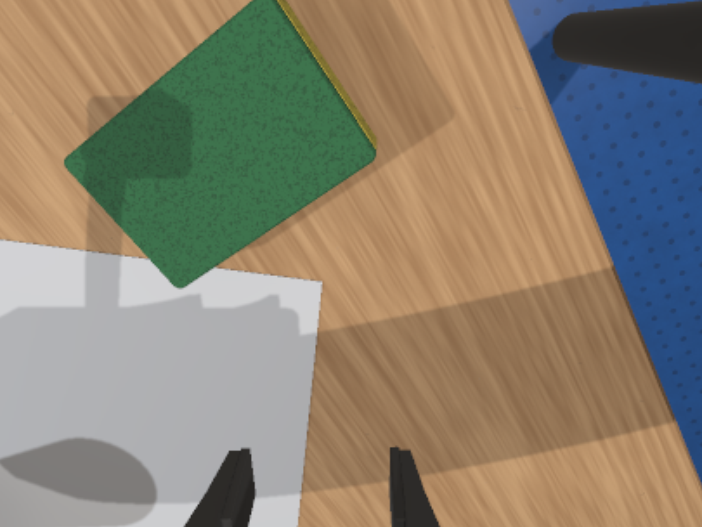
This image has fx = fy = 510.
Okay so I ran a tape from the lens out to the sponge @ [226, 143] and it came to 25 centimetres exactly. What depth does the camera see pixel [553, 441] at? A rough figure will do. 36 centimetres.
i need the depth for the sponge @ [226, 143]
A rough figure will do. The answer is 25 centimetres.
